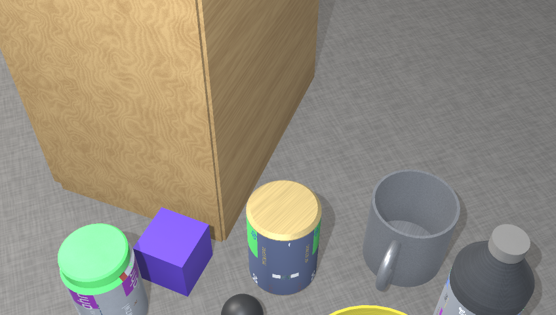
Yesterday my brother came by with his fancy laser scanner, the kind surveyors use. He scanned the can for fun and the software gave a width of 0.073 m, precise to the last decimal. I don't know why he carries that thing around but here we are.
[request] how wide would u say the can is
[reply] 0.073 m.
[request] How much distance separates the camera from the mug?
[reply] Approx. 0.742 m.
